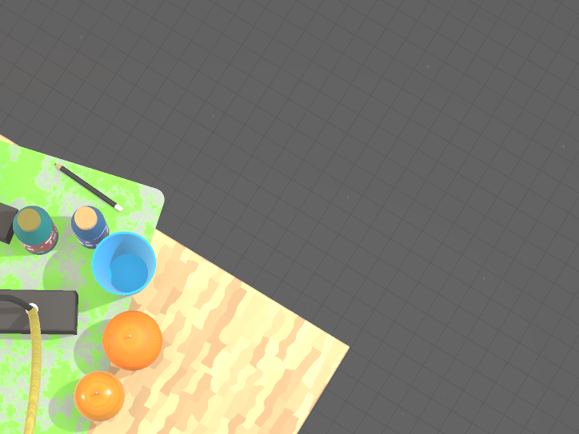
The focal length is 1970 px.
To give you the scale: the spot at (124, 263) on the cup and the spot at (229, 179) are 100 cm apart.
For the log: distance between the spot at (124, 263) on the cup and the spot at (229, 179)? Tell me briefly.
100 cm

